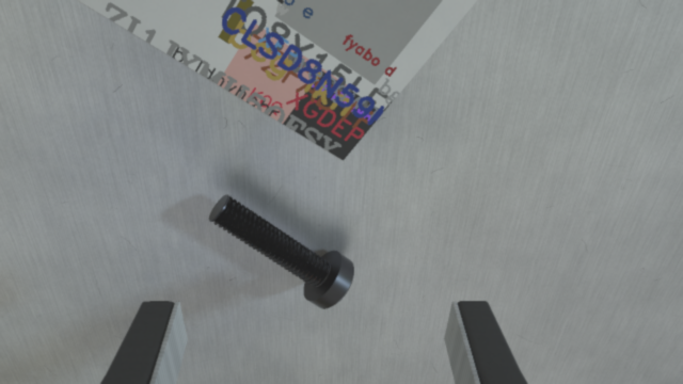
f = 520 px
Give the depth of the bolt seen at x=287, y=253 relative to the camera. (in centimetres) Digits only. 16.3
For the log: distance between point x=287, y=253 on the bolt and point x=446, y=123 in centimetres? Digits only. 6.3
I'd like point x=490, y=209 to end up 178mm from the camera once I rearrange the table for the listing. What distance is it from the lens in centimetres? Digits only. 17.2
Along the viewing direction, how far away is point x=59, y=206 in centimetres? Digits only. 16.5
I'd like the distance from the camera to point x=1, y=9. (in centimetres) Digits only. 13.1
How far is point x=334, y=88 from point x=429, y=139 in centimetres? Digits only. 3.3
